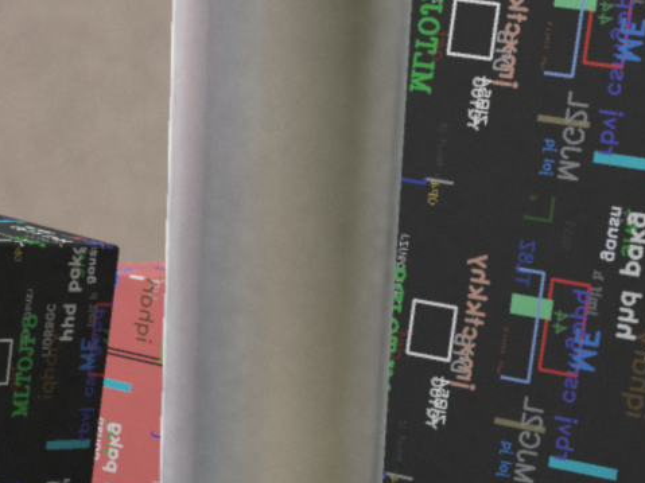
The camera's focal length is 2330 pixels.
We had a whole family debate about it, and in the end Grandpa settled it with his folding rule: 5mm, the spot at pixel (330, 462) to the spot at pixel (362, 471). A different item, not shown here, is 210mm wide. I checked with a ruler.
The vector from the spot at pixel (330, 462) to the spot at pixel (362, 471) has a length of 5mm.
